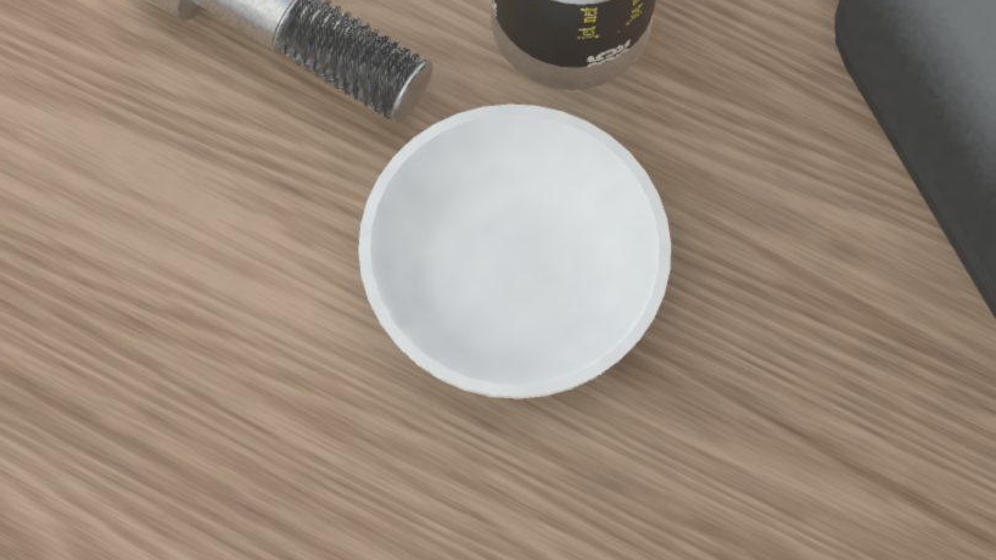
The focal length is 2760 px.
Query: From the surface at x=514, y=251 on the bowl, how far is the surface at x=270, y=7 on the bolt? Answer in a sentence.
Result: The segment joining the surface at x=514, y=251 on the bowl and the surface at x=270, y=7 on the bolt has a length of 0.092 m.
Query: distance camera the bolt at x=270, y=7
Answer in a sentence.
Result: Seen from the camera, the bolt at x=270, y=7 lies at a depth of 0.739 m.
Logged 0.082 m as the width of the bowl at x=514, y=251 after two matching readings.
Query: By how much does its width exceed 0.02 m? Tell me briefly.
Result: That would be 0.062 m.
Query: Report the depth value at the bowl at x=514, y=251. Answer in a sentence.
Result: Along the camera's viewing axis, the bowl at x=514, y=251 is 0.75 m out.
